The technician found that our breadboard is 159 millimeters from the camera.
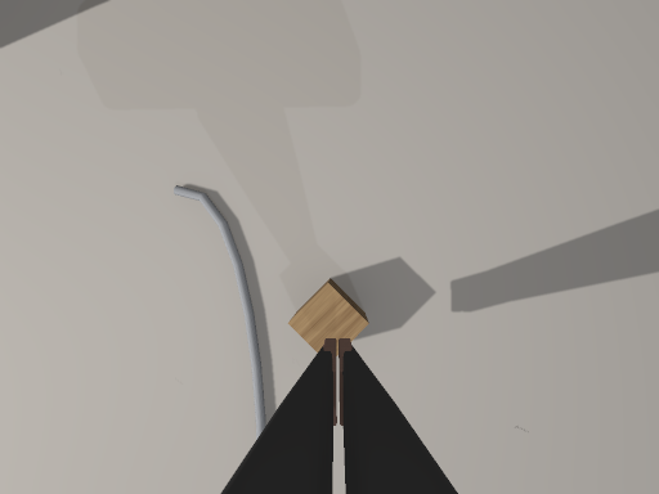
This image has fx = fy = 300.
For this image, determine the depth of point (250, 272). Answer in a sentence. Point (250, 272) sits about 182 millimeters away.
